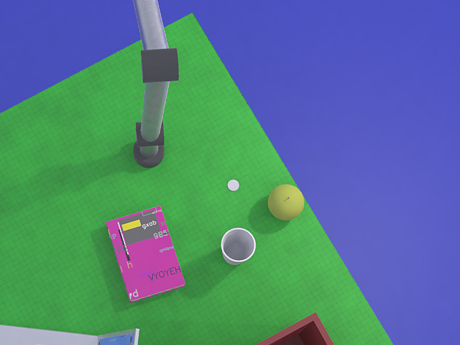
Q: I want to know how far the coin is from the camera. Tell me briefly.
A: Maybe 2.67m.
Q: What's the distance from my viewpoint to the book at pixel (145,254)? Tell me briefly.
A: Roughly 2.6m.
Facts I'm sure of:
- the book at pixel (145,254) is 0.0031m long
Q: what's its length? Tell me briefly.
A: 0.0031m can't be right. It looks like about 0.18m.
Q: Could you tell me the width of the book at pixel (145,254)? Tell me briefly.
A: About 0.12m.
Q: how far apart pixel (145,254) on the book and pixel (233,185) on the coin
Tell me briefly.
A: About 0.25m.
